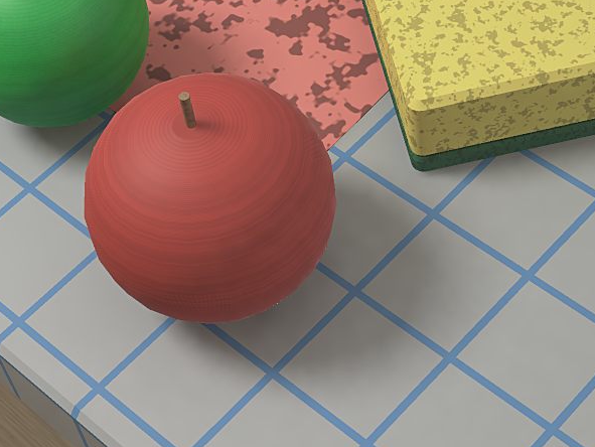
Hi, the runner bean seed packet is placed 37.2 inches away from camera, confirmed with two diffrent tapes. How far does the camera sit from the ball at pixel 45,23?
15.5 inches.
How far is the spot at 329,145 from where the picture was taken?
16.7 inches.
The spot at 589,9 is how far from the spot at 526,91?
1.2 inches.
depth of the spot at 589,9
15.9 inches.
